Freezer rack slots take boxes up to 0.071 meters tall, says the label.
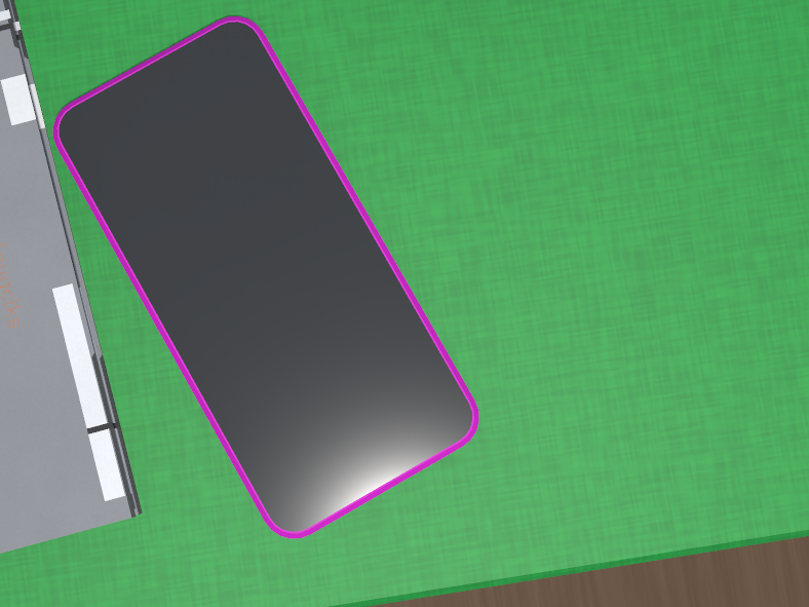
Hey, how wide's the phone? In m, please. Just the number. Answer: 0.069
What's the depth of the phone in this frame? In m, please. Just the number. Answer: 0.483
